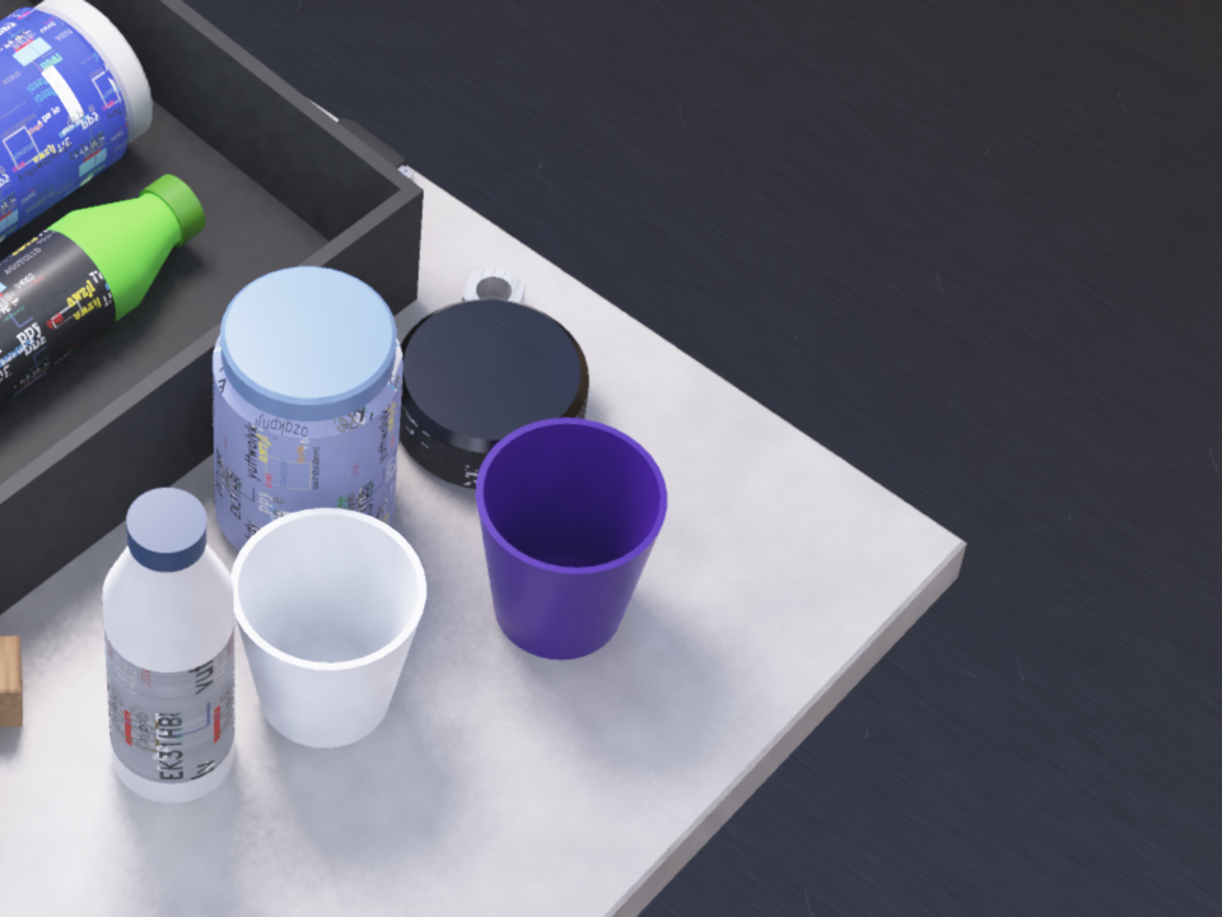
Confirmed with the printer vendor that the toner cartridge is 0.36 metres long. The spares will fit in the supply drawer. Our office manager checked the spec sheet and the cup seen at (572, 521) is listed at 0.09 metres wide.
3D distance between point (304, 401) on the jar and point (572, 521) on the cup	0.18 metres
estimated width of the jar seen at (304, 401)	0.09 metres
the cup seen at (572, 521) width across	0.09 metres
